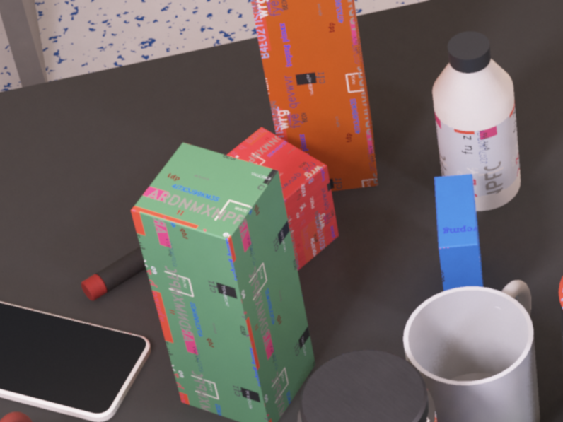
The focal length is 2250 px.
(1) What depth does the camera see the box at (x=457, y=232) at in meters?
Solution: About 1.54 meters
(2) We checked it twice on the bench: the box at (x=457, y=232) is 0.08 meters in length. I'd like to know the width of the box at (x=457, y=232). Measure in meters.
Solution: About 0.03 meters
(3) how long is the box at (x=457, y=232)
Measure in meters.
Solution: 0.08 meters
